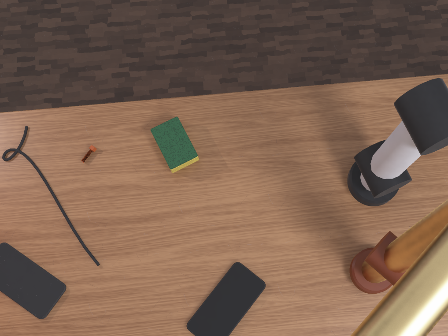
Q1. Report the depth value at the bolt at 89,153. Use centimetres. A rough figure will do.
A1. 120

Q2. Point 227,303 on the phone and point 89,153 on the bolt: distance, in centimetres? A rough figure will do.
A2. 40

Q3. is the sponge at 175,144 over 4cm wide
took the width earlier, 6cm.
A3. yep

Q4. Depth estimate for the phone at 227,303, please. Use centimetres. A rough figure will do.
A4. 116

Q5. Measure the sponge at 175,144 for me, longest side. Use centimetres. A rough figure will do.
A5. 10

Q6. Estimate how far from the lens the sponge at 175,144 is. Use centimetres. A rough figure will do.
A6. 122

